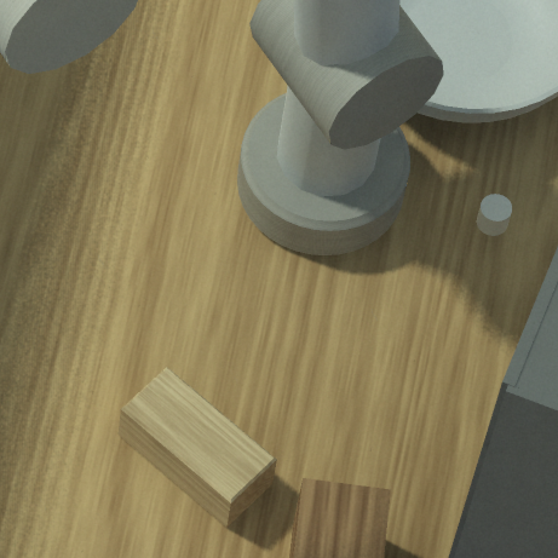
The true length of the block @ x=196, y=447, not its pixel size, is 9 cm.
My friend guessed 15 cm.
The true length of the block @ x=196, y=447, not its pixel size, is 9 cm.
